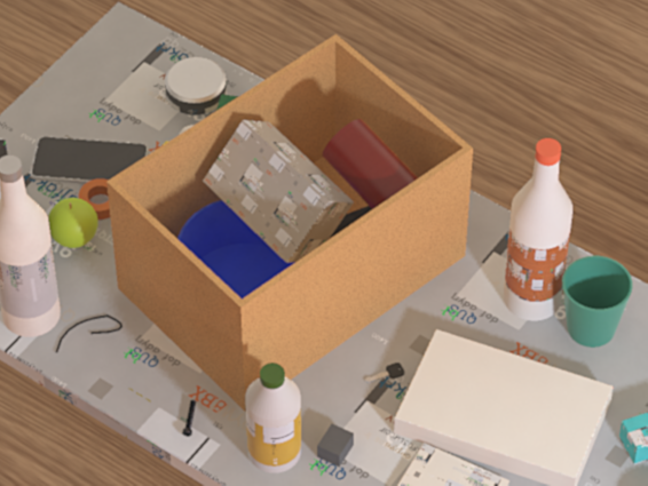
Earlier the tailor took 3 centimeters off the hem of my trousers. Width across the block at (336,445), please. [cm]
around 4 centimeters

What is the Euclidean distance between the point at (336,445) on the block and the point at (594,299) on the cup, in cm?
around 41 centimeters

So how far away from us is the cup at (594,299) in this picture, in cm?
around 326 centimeters

